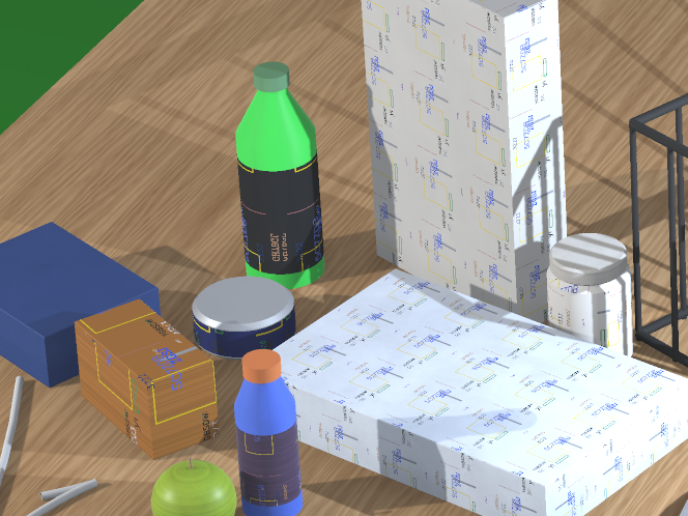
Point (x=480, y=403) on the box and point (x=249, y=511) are 20 centimeters apart.
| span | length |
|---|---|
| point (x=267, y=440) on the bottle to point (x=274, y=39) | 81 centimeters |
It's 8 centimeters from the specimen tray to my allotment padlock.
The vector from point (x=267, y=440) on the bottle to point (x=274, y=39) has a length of 81 centimeters.
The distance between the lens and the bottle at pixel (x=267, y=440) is 375 centimeters.
